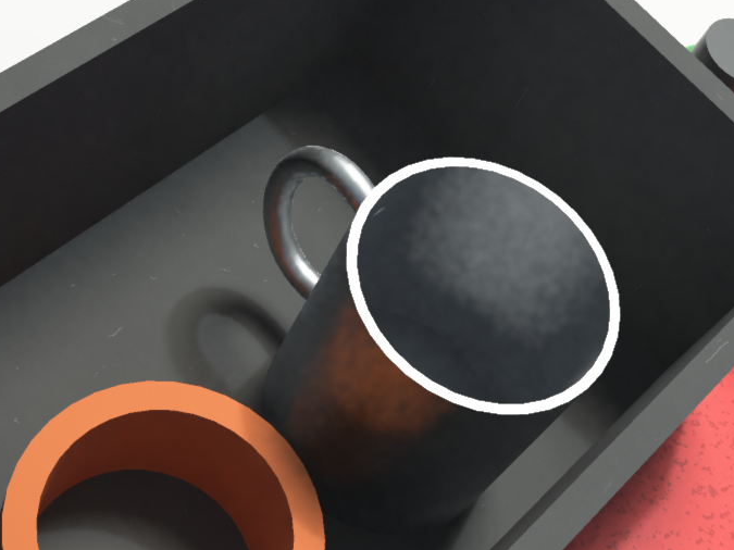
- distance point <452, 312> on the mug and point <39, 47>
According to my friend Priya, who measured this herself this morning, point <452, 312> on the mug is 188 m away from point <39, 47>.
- Roughly 188 mm. The 188 m figure must have the wrong number or unit.
